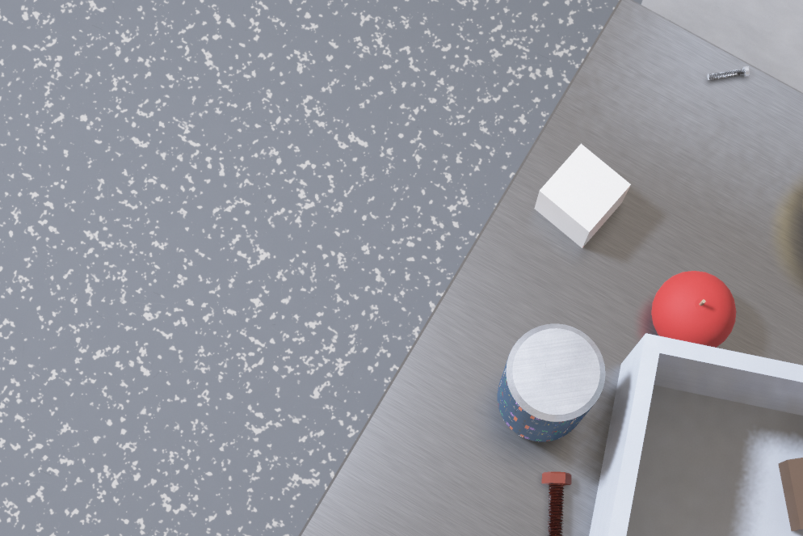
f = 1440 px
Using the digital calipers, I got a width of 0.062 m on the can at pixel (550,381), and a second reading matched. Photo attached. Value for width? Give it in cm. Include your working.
Real size = 6.2 cm (given)
No estimate is needed, so the answer is 6.2 cm.
